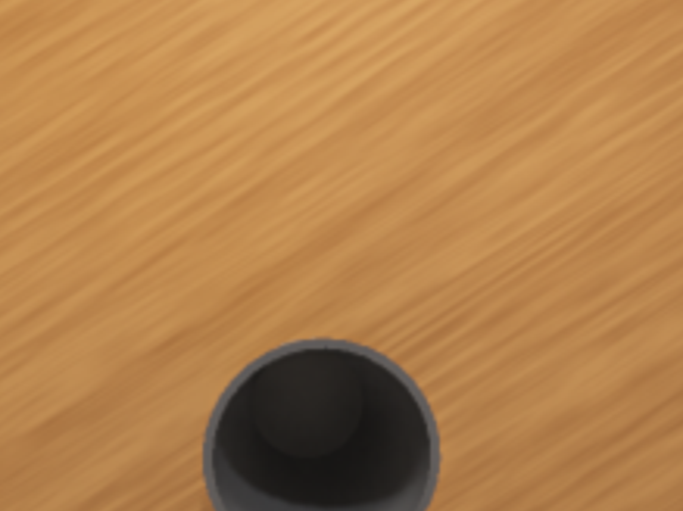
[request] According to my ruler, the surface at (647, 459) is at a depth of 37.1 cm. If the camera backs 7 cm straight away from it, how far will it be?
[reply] 44.1 cm.
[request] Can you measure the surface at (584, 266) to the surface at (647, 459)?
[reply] ~8.5 cm.
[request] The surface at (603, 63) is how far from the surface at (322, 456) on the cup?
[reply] ~19.5 cm.
